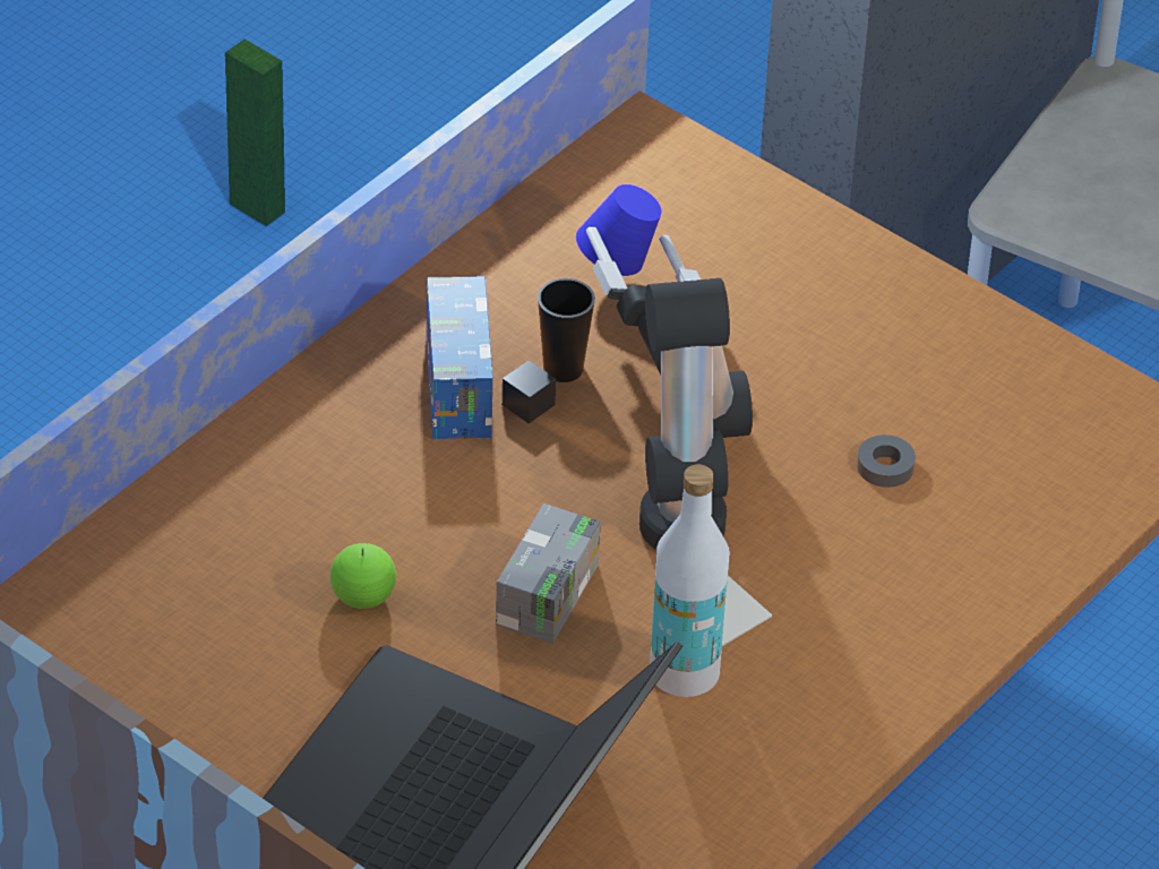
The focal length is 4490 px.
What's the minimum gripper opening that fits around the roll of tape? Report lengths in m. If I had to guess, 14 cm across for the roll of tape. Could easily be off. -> 0.07
